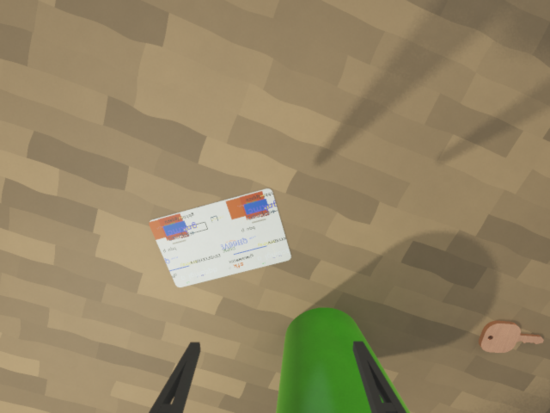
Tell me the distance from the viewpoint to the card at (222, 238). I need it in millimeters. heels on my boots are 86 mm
202
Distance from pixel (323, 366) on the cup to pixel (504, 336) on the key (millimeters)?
163
